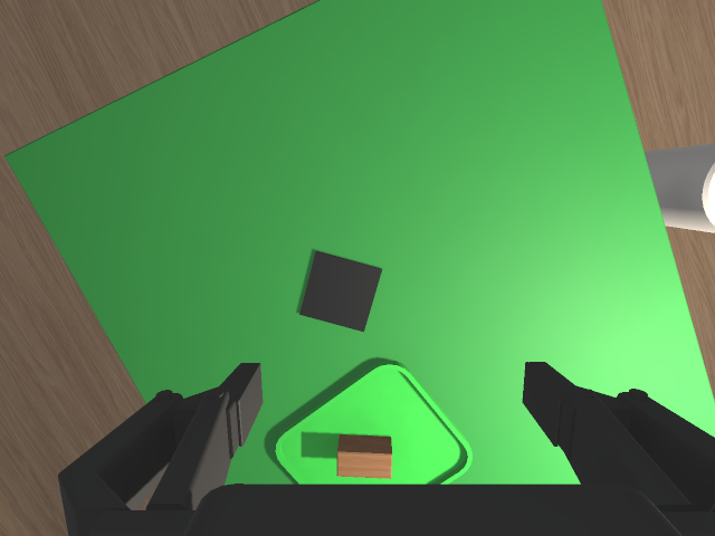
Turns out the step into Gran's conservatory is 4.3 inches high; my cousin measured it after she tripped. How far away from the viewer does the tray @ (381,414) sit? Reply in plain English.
The distance from the camera to the tray @ (381,414) is 17.9 inches.
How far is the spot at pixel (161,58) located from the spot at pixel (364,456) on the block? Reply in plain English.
In the real scene, the spot at pixel (364,456) on the block and the spot at pixel (161,58) are separated by 46.6 inches, point to point.
